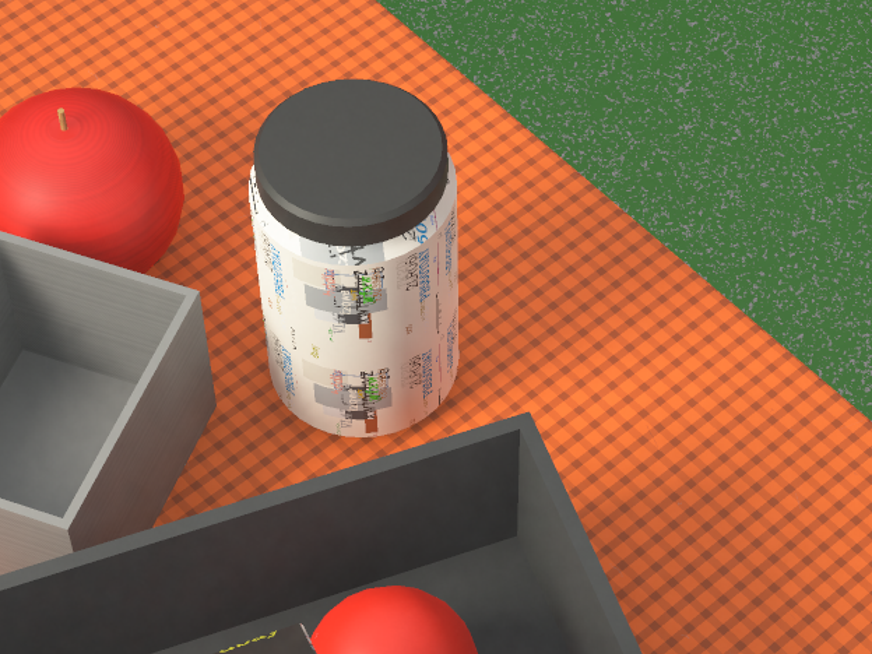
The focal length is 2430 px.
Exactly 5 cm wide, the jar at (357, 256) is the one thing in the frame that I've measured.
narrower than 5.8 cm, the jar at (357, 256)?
Yes
